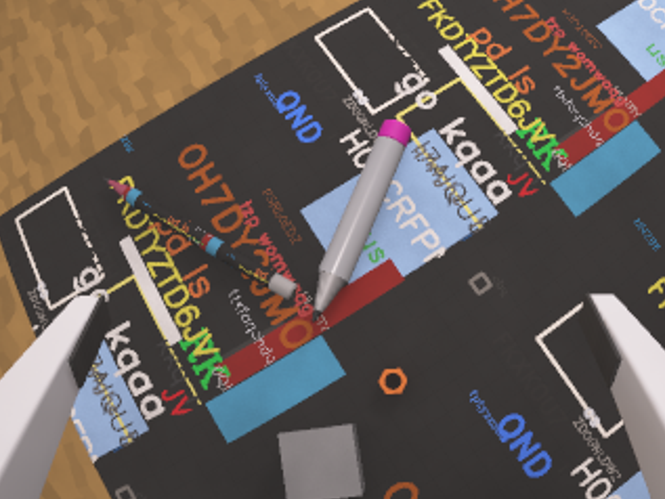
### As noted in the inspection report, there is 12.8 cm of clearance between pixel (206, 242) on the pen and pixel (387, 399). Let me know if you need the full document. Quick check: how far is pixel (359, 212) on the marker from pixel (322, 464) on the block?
13 cm

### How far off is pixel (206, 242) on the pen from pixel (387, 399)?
12.8 cm

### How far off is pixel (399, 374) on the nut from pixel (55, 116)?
104.4 cm

